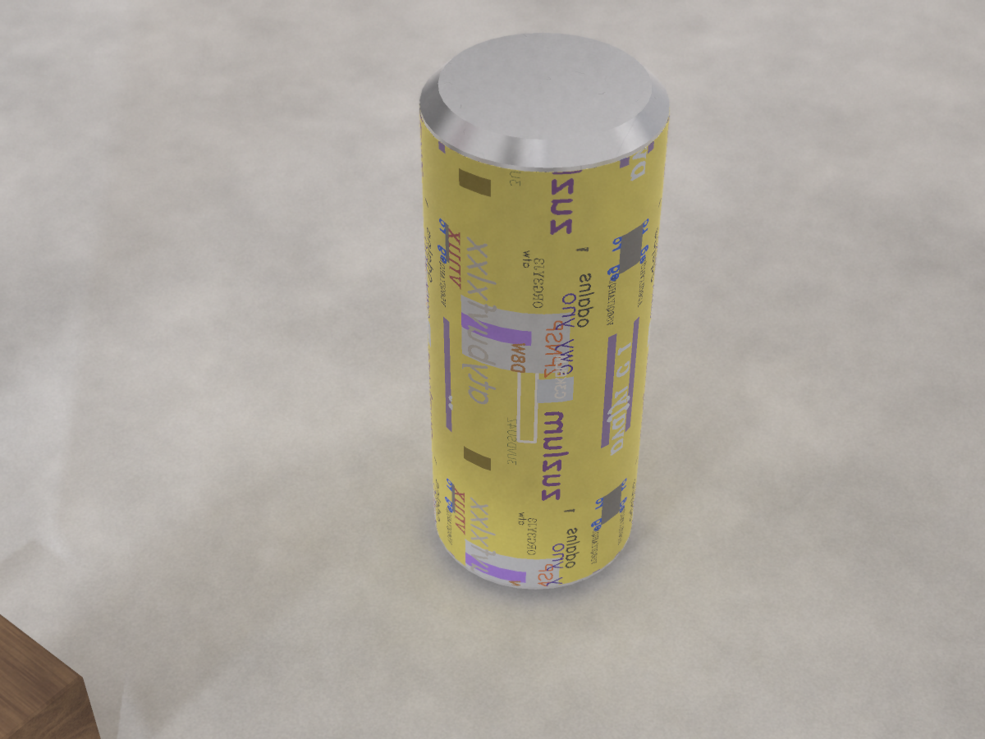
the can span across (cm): 5.1
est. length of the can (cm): 13.8
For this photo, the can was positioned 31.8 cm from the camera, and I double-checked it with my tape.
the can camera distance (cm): 31.8
